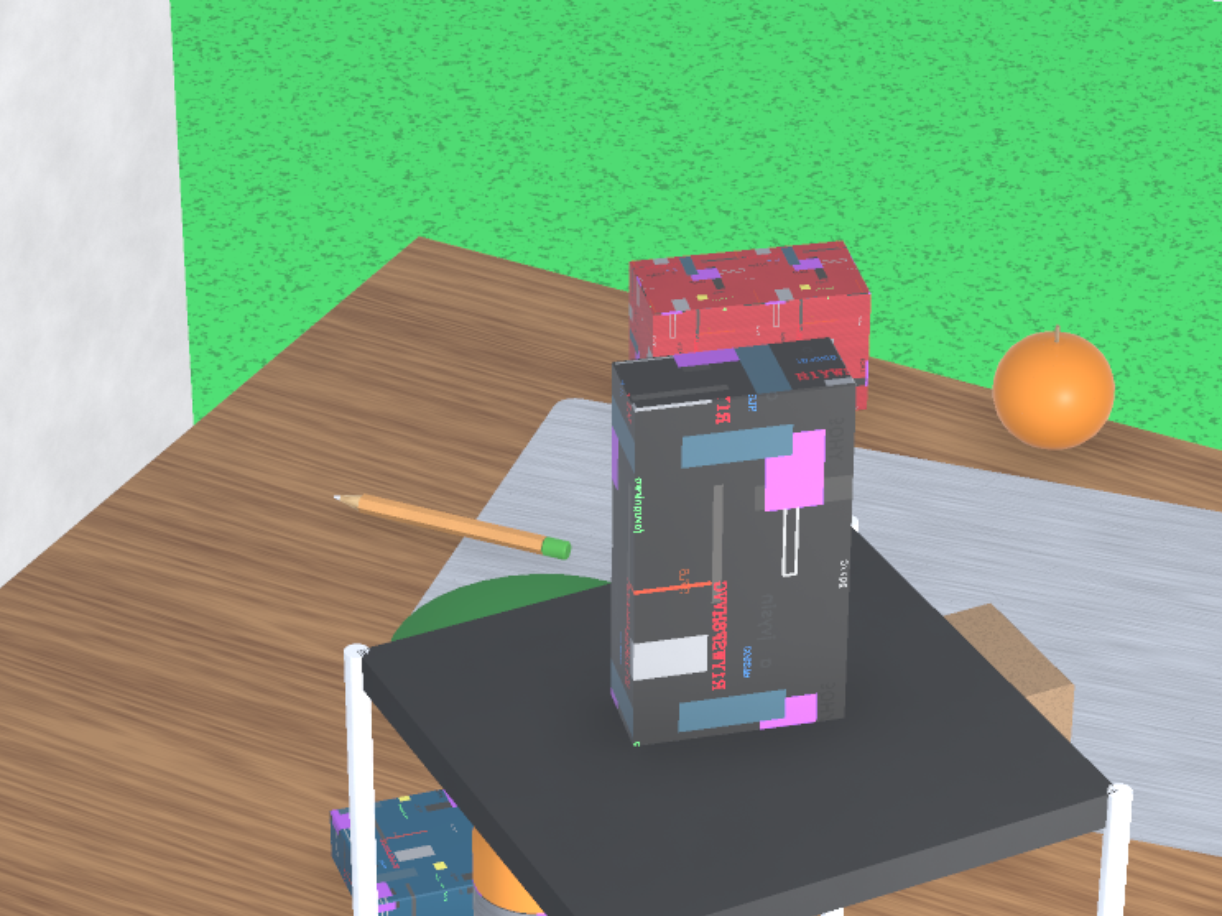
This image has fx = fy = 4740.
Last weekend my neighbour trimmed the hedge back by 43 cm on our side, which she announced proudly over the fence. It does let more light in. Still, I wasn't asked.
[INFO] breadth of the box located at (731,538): 9 cm
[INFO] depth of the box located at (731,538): 186 cm
